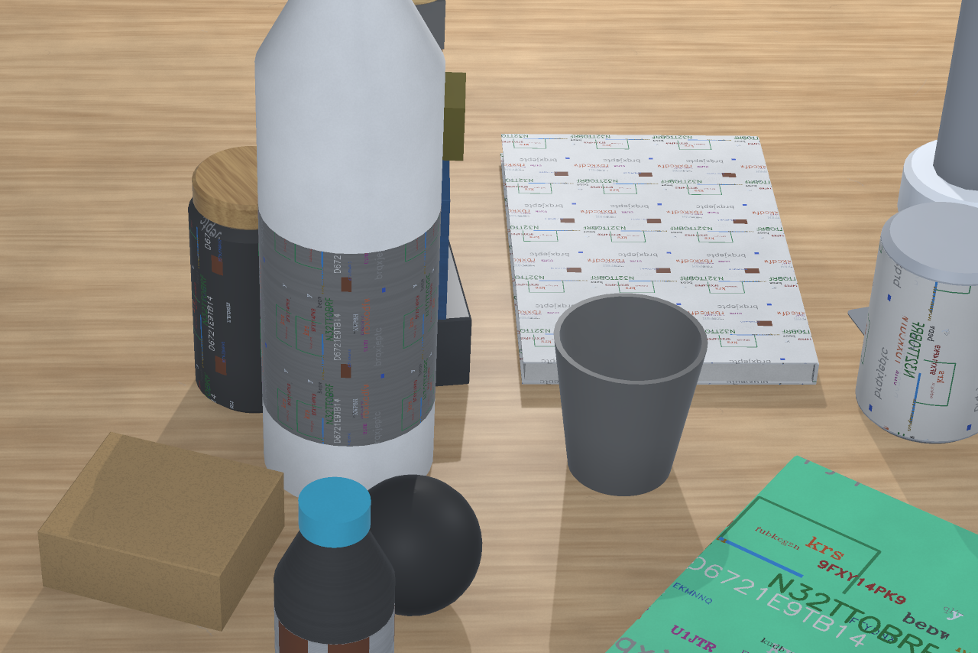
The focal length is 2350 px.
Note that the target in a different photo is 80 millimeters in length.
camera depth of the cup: 1158 millimeters
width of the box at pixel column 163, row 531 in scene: 104 millimeters
